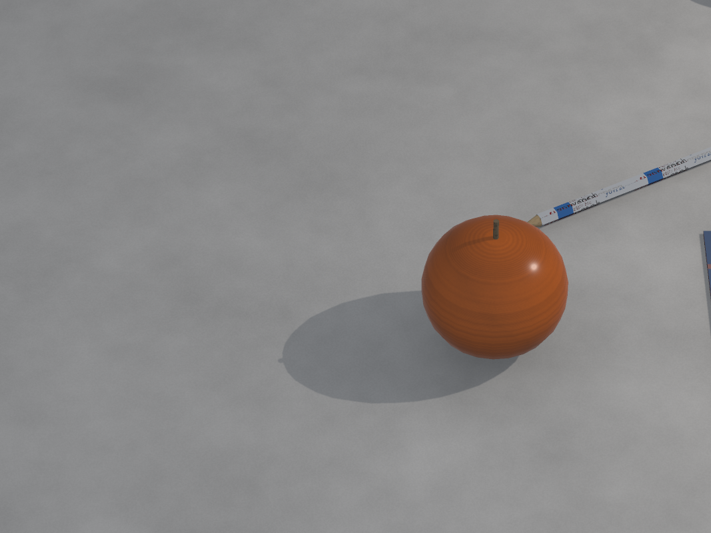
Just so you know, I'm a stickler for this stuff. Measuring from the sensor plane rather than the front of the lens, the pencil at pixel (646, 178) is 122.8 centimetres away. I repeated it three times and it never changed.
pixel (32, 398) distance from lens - 113.7 centimetres
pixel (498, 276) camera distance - 110.7 centimetres
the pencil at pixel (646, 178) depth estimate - 122.8 centimetres
